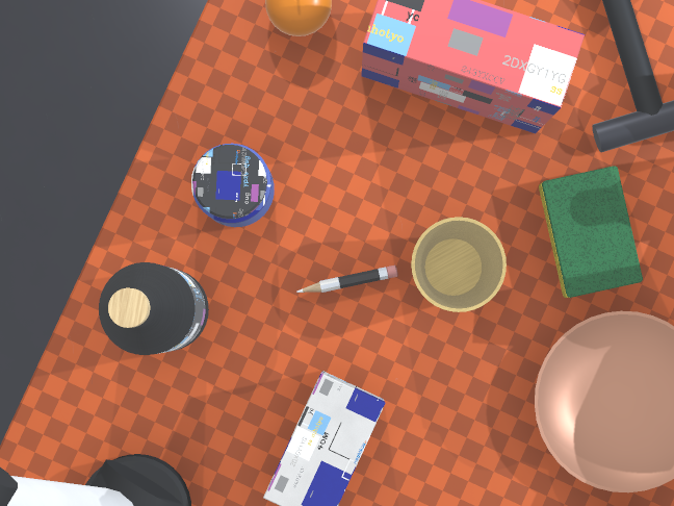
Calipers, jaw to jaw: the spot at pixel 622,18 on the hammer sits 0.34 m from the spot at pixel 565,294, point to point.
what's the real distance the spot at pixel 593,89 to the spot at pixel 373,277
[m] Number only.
0.35

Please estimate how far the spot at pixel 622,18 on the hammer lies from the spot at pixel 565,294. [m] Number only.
0.34

